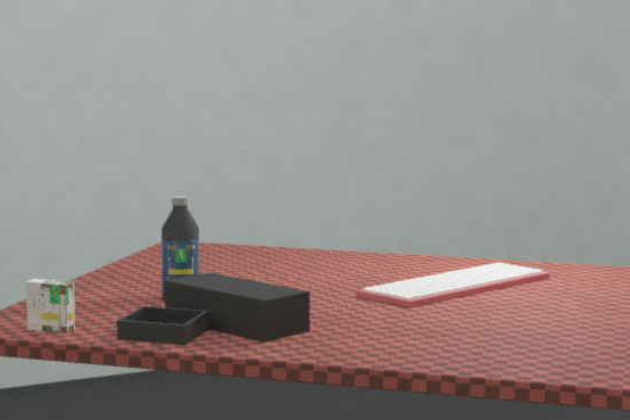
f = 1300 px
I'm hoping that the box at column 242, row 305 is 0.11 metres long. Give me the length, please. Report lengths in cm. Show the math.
Distance from the camera ≈ 217.1 cm
Endpoints: (165, 293), (308, 320)
Apparent size = sqrt((308 - 165)^2 + (320 - 293)^2) = 146 px
Actual size = distance from the camera * apparent size / focal length = 217.1 * 146 / 1300 = 24.4 cm
